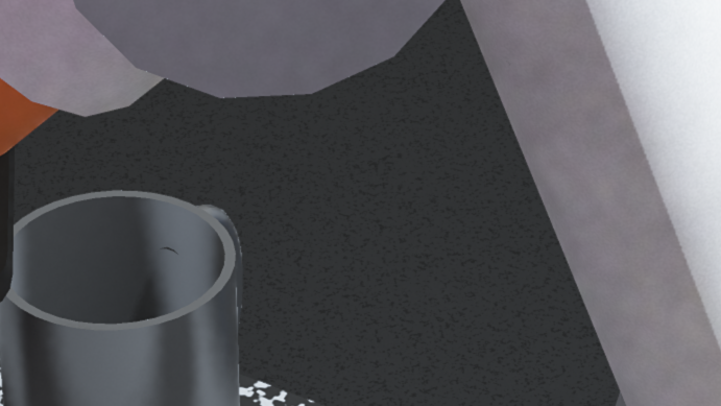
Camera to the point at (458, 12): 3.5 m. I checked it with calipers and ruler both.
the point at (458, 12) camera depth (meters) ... 3.5
